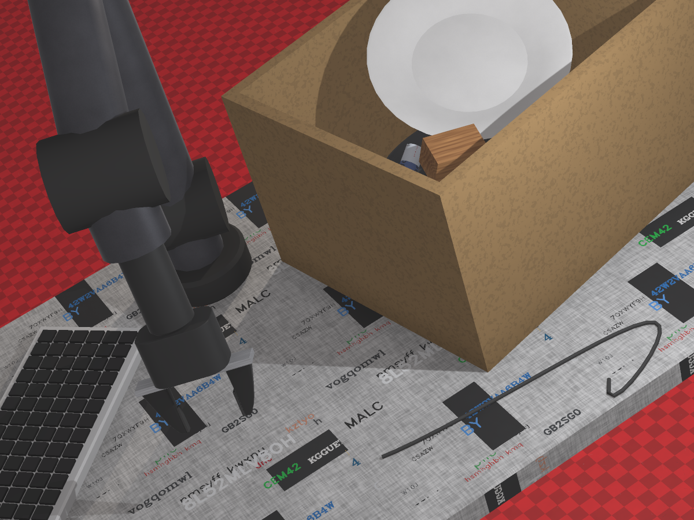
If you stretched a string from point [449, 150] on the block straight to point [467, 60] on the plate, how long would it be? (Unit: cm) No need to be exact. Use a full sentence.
Taking depth into account, point [449, 150] on the block and point [467, 60] on the plate are 15 centimeters apart.
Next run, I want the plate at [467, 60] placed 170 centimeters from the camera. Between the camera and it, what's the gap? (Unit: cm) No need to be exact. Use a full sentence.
The distance from the camera to the plate at [467, 60] is 156 centimeters.
